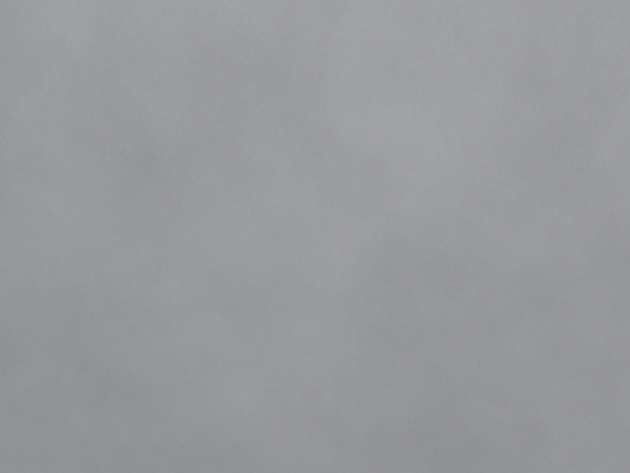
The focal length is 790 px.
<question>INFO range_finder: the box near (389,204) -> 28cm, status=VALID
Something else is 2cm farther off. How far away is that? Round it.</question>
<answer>30cm</answer>
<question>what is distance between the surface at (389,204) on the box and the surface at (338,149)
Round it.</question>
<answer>3cm</answer>
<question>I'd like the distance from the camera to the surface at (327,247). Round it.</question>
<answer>29cm</answer>
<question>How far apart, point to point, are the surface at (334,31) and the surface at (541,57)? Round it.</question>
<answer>7cm</answer>
